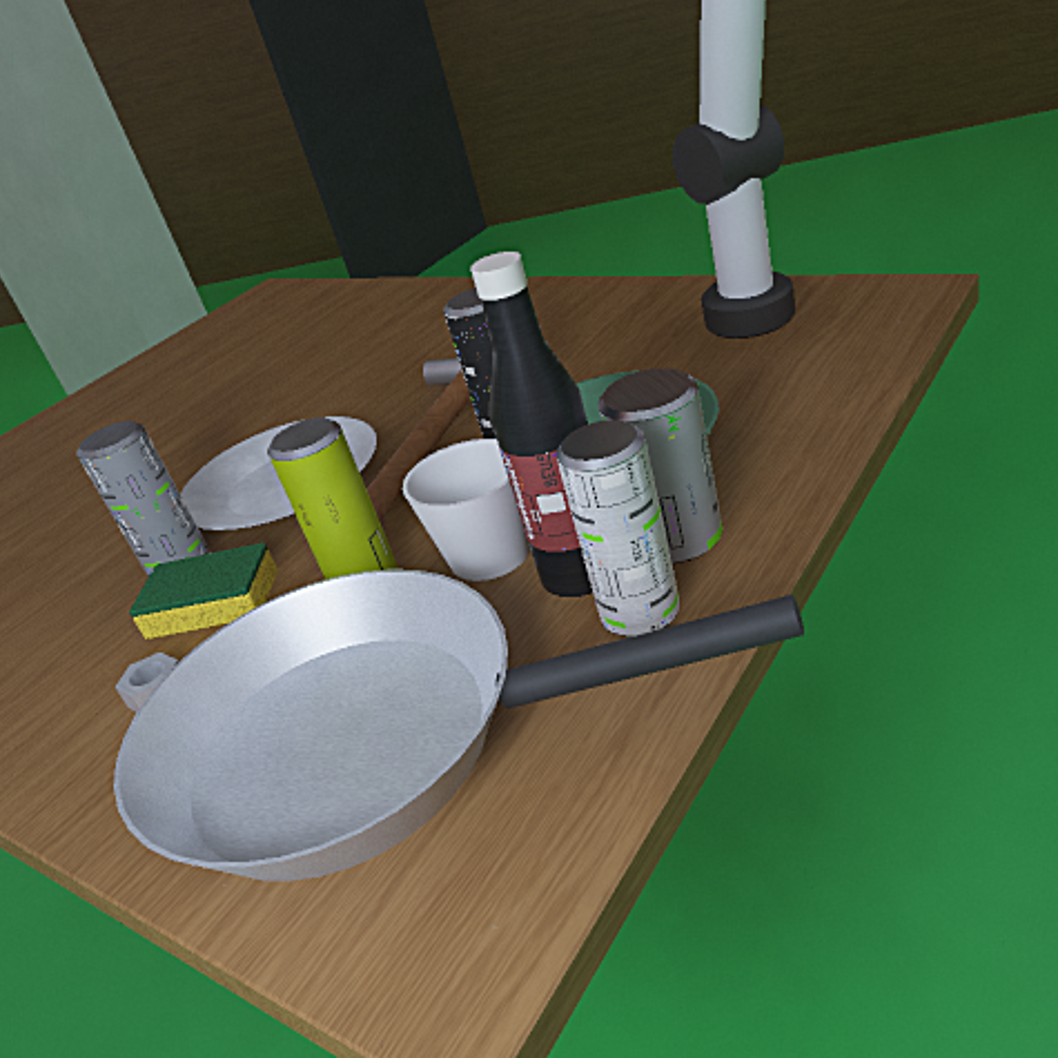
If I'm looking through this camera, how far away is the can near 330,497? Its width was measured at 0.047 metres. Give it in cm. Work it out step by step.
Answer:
Real size ≈ 4.7 cm (as stated)
Opposite edges: (297, 516), (363, 489)
Size in pixels = √((363 − 297)² + (516 − 489)²) = 71 px
Focal length ≈ 980 px
Depth = focal length × real size / size in pixels = 980 × 4.7 / 71 = 64.9 cm
